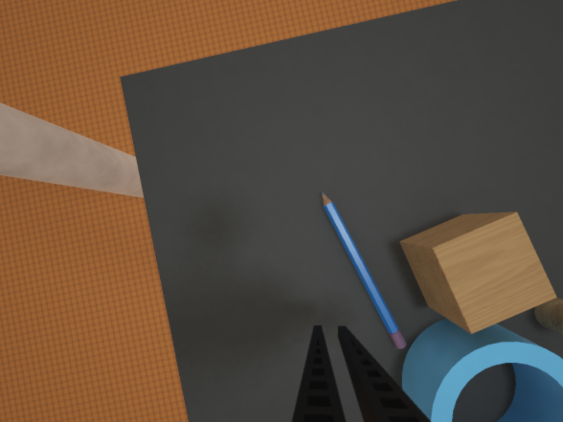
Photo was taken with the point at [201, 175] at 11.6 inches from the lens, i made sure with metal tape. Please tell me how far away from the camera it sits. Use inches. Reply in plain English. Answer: It's 11.6 inches away.
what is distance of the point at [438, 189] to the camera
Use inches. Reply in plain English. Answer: Depth: 10.9 inches.
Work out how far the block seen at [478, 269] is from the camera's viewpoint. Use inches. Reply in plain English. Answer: Depth: 8 inches.
